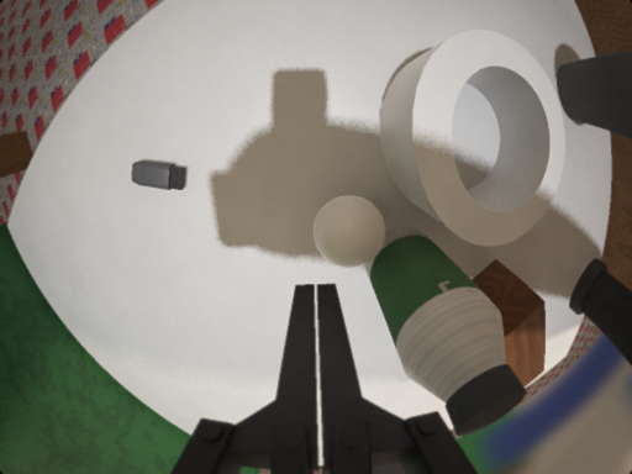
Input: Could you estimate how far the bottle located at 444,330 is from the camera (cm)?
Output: 7.7
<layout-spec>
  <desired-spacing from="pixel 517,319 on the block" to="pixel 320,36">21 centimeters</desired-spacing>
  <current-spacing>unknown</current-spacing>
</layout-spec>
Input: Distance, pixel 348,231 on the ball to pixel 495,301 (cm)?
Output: 13.3
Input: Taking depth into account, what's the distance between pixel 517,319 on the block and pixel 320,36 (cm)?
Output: 21.9
